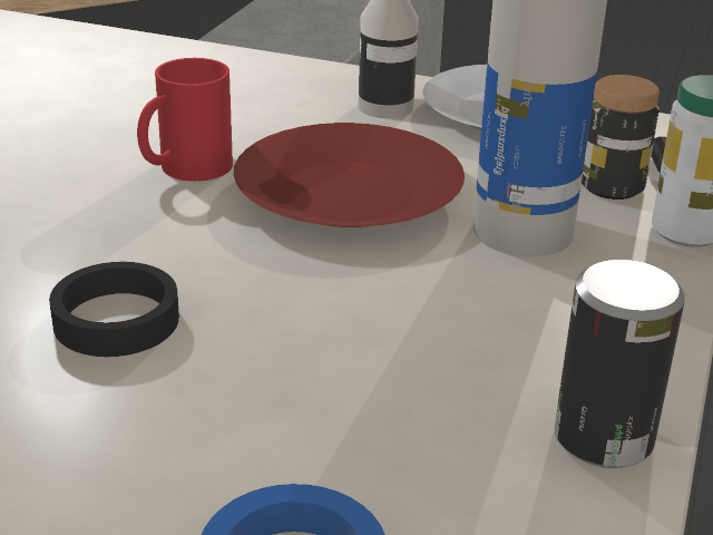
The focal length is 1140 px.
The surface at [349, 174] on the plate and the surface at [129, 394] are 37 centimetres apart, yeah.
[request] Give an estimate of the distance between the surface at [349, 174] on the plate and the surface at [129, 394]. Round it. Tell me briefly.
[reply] It's 37 centimetres.
